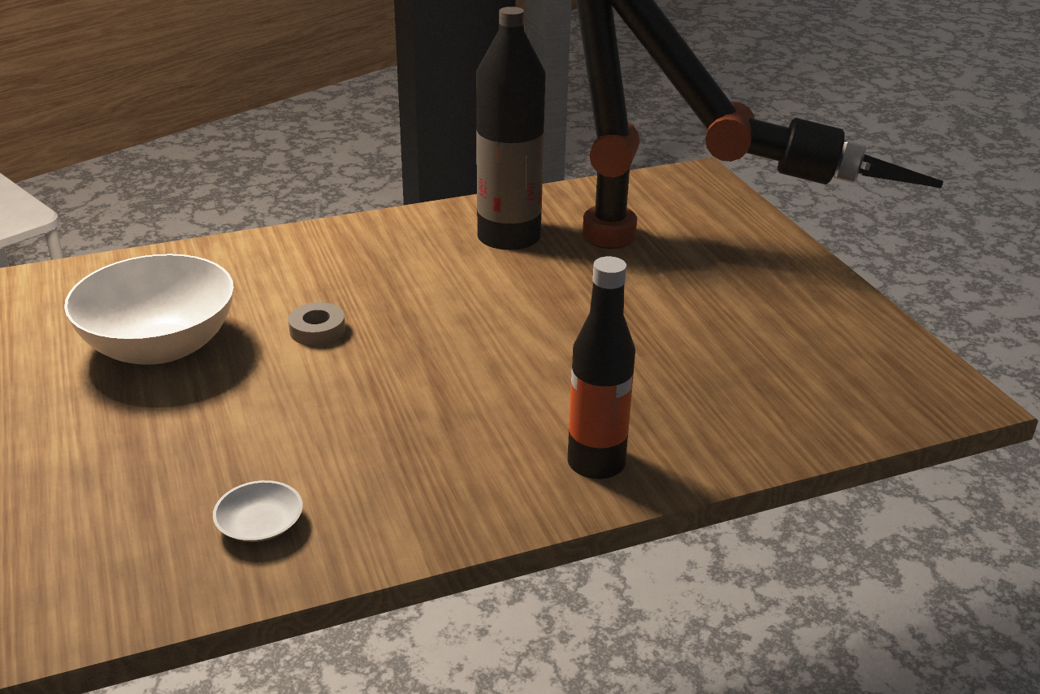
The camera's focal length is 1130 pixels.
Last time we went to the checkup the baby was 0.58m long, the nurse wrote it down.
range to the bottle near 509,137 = 1.44m
